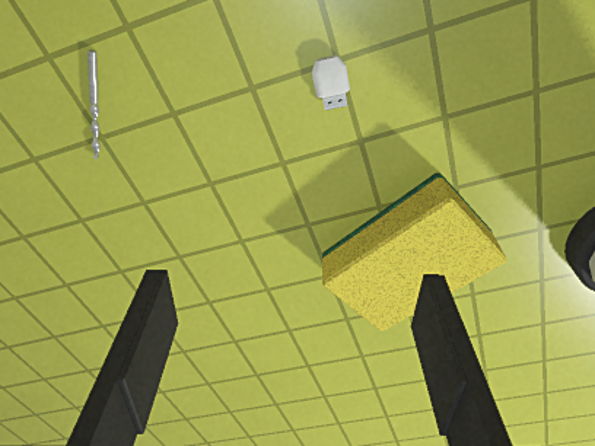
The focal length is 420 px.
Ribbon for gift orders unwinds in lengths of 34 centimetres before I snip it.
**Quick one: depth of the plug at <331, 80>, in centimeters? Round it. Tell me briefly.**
Approximately 24 centimetres.

